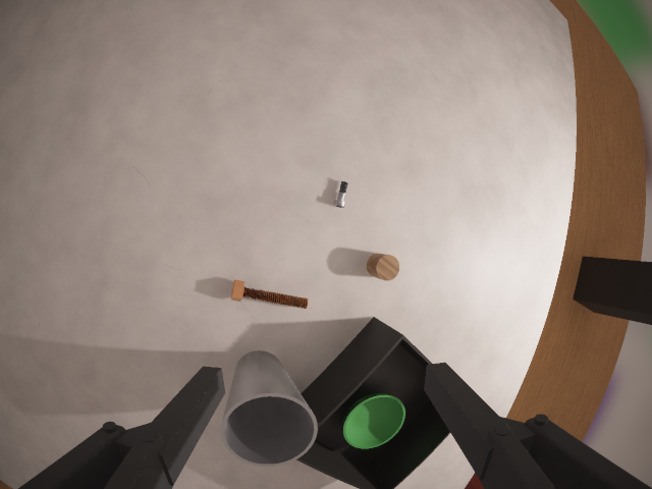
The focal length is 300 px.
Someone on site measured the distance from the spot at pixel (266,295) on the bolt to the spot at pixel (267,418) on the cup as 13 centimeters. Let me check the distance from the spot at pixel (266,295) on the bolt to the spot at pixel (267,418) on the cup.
13 centimeters

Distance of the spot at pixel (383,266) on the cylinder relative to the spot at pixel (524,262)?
28.7 centimeters

